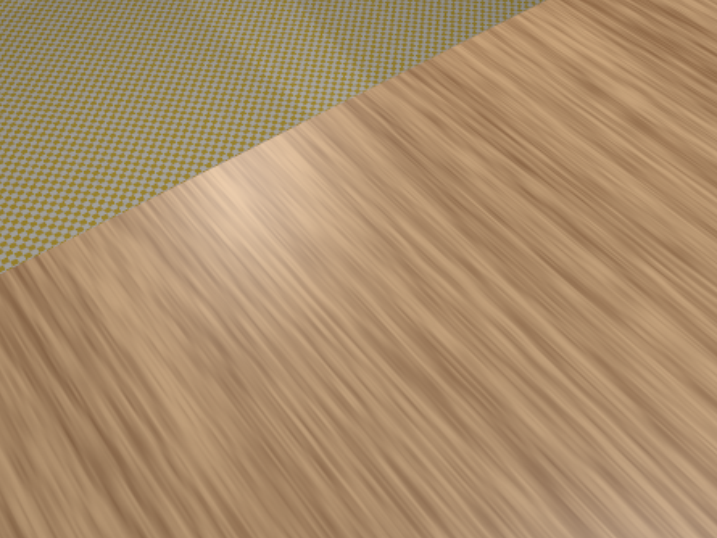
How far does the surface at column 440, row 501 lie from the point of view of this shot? 24.9 cm
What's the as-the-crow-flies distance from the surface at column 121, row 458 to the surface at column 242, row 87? 124.6 cm
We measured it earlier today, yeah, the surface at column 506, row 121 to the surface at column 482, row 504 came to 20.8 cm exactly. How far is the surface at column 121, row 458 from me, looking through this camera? 25.2 cm
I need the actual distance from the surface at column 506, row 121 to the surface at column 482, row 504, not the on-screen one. 20.8 cm
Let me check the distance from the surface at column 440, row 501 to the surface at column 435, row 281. 9.9 cm
